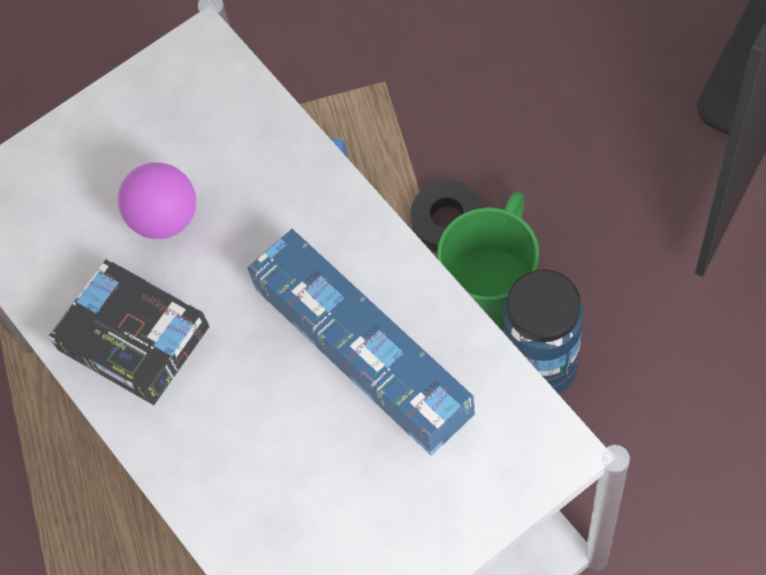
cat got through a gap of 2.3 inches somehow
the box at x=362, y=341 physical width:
1.9 inches
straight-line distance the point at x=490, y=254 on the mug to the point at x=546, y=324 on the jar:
7.9 inches
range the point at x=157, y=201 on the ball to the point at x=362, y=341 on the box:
7.2 inches
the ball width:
2.2 inches
